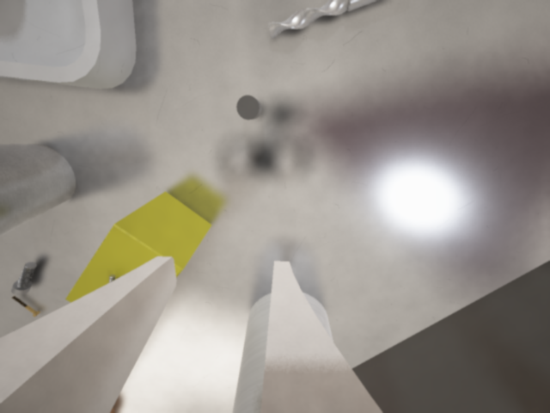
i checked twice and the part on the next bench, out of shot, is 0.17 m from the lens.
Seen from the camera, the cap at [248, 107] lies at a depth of 0.152 m.
